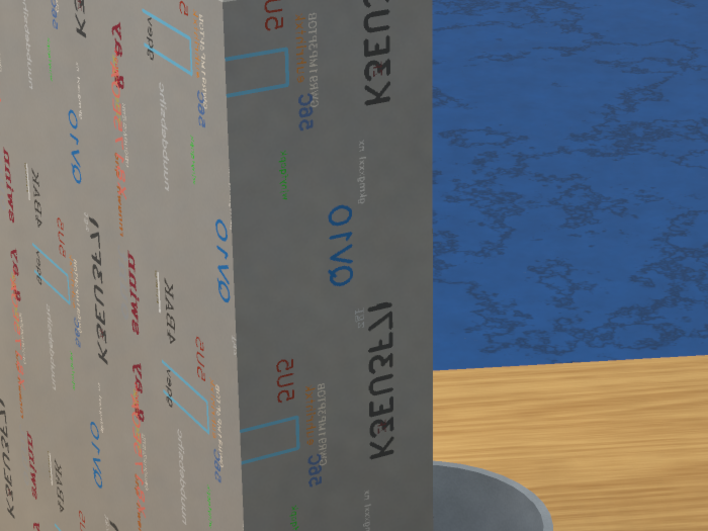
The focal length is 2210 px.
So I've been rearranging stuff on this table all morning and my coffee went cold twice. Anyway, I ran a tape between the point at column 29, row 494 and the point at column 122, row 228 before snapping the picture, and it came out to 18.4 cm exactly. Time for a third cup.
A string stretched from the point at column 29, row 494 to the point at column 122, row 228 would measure 18.4 cm.
